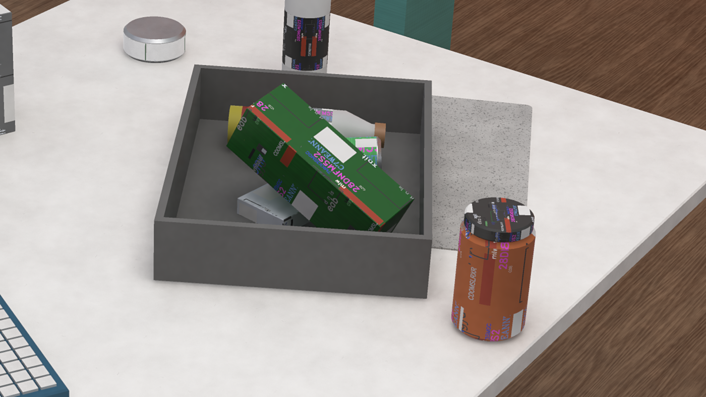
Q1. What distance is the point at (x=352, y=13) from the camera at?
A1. roughly 4.45 m

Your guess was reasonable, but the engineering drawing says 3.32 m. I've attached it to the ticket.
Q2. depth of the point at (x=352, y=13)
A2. 3.32 m

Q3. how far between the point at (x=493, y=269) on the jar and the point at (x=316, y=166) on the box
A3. roughly 0.19 m

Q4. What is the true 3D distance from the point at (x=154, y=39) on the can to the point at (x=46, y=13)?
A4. roughly 0.17 m

